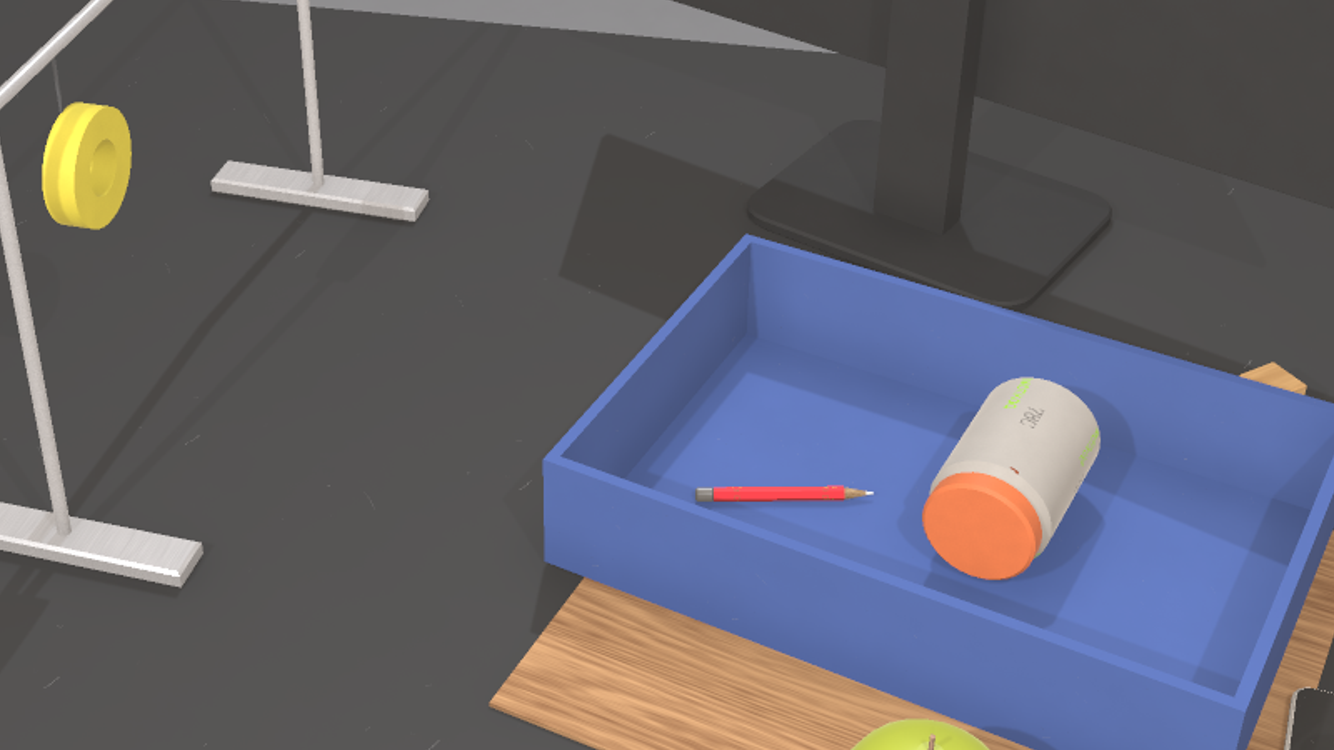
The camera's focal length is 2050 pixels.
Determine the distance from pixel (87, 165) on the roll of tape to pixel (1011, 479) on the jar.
about 52.9 centimetres

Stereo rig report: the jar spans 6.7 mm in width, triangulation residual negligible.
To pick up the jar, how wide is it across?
About 6.7 centimetres, going by the photo. Is 6.7 mm a typo?

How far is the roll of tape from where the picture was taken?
about 110.8 centimetres

